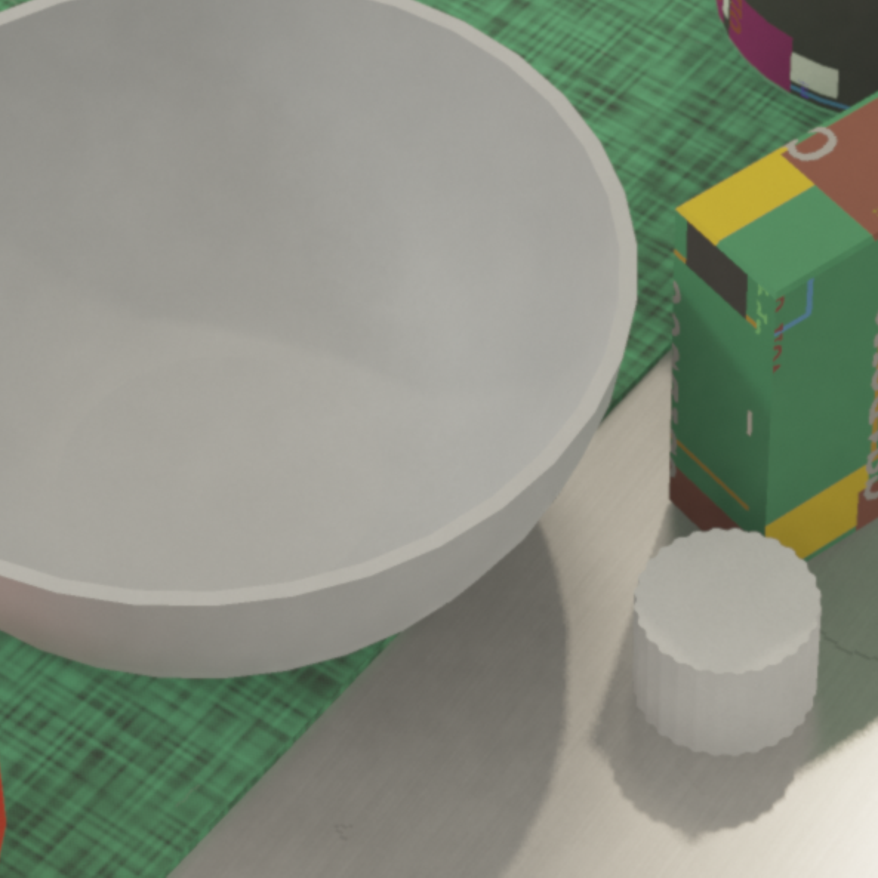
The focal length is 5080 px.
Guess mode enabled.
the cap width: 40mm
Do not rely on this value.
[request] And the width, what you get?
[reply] It measures about 31mm.
